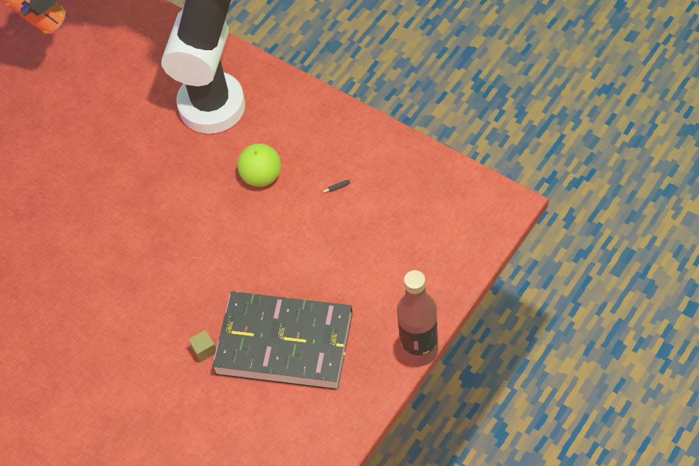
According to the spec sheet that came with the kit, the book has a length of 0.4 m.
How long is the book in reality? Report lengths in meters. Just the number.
0.4
